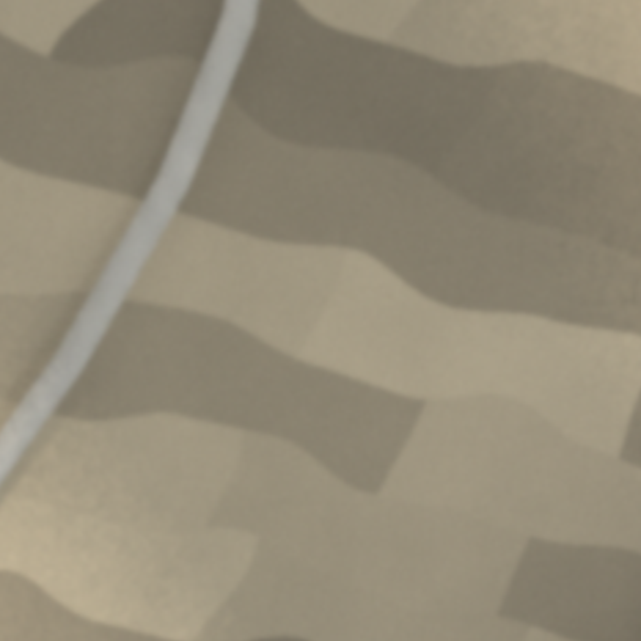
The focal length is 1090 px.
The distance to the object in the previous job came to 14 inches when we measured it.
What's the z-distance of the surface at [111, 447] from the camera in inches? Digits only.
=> 6.6
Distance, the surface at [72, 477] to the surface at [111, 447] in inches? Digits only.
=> 0.3
